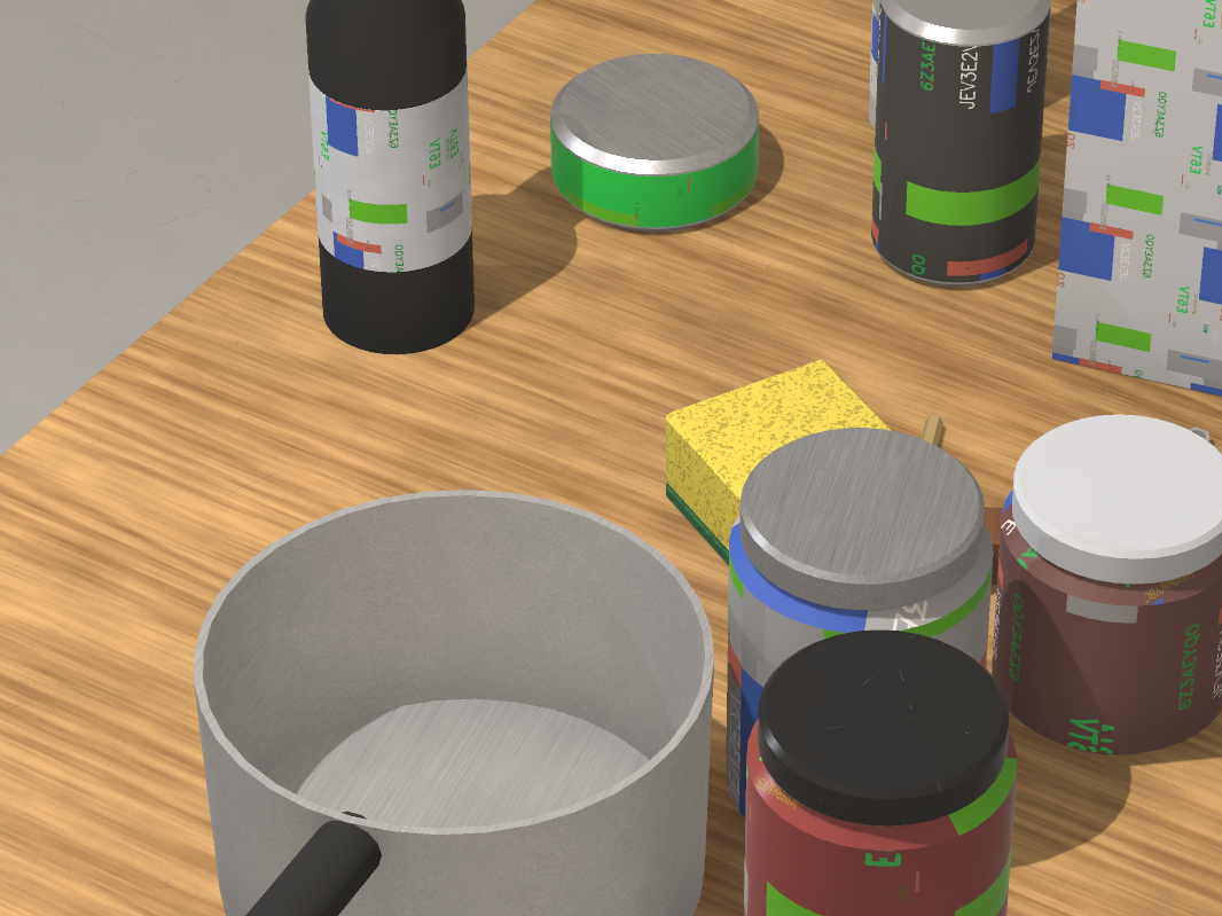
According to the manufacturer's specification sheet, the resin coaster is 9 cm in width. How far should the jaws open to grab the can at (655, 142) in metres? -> 0.08
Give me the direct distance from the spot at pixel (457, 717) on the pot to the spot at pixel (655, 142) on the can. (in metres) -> 0.32
